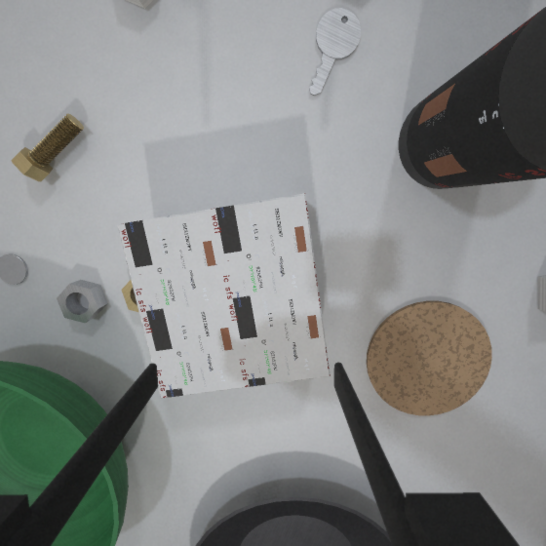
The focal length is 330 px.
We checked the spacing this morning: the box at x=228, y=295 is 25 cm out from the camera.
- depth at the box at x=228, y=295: 25 cm.
